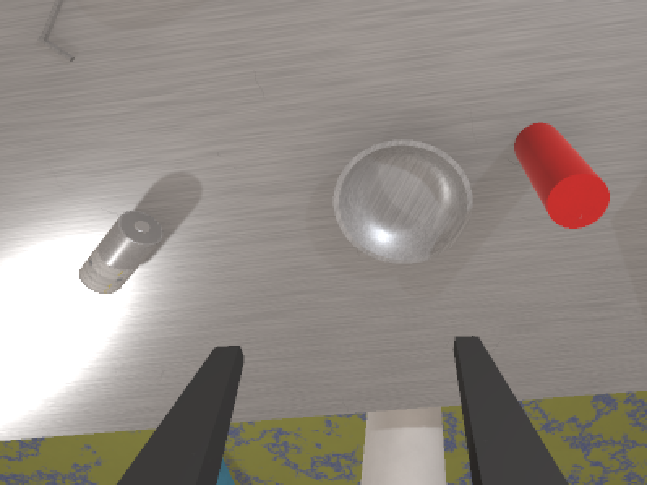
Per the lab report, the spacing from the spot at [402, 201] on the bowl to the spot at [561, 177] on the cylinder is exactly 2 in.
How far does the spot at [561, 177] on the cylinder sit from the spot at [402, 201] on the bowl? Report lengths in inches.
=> 2 in
